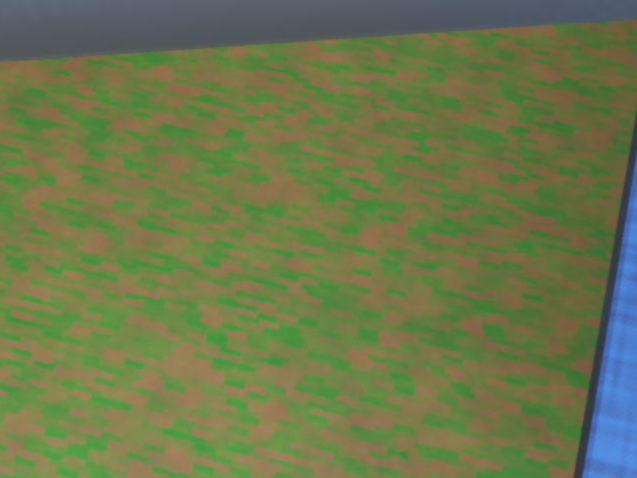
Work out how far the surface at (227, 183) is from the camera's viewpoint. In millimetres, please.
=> About 1618 mm from the camera.
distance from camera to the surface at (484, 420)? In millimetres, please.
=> Approximately 1432 mm.
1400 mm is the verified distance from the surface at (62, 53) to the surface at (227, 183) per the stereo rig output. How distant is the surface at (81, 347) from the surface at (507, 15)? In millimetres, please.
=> It comes to 1360 mm.
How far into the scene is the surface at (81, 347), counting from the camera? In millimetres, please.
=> 1466 mm.
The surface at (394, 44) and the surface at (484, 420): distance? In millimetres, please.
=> 628 mm
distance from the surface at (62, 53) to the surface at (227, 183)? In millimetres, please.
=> No need to estimate: it's 1400 mm.
